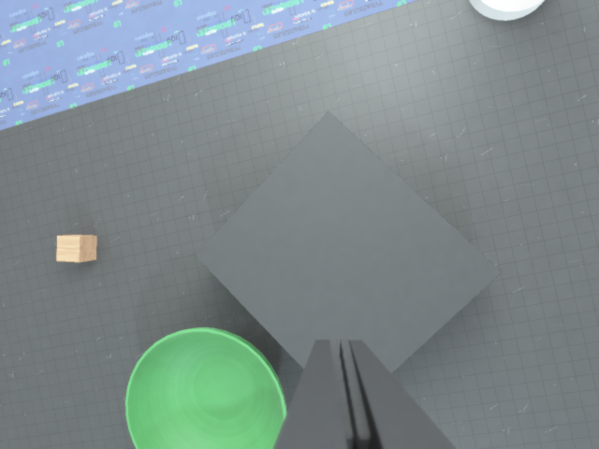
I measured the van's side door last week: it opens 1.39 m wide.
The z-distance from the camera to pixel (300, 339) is 0.35 m.
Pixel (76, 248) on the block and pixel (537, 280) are 0.55 m apart.
